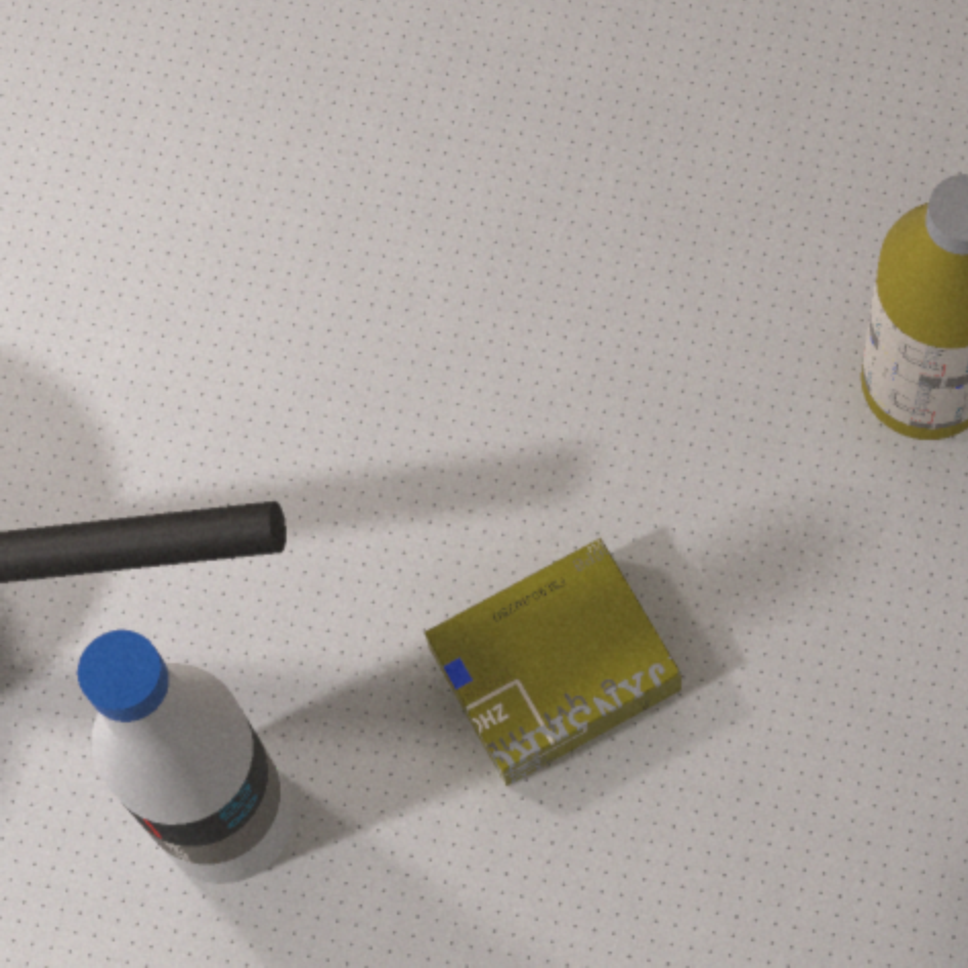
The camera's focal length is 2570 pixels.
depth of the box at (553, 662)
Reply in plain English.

The z-distance from the camera to the box at (553, 662) is 113.7 cm.

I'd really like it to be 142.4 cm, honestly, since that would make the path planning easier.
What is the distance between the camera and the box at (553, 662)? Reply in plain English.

The distance from the camera to the box at (553, 662) is 113.7 cm.

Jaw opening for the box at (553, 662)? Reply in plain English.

The span of the box at (553, 662) from edge to edge is 9 cm.

